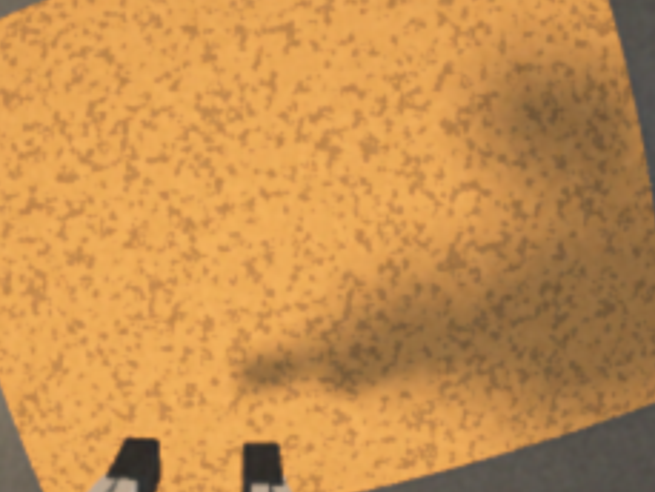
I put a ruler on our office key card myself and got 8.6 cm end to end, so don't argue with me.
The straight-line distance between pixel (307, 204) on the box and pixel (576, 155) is 8.4 cm.
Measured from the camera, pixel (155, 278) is 17.1 cm away.
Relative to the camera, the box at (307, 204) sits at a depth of 17.1 cm.
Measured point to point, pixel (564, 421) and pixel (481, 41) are 12.3 cm apart.
